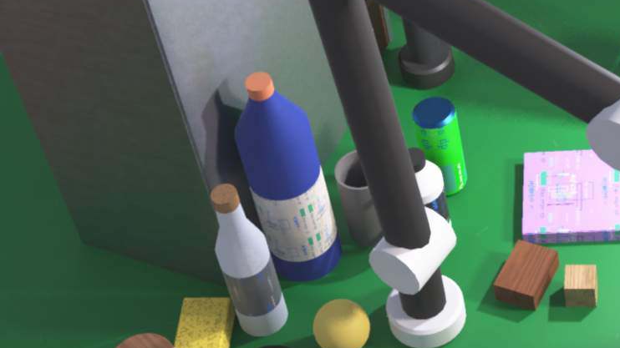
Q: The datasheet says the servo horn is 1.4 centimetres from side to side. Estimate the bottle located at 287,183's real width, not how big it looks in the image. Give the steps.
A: Distance ≈ 217.4 cm
Opposite edges: (250, 186), (320, 166)
Span in pixels = sqrt((320 - 250)^2 + (186 - 166)^2) = 73 px
Focal length ≈ 1850 px
Real span = distance * span in pixels / focal length = 217.4 * 73 / 1850 = 8.6 cm
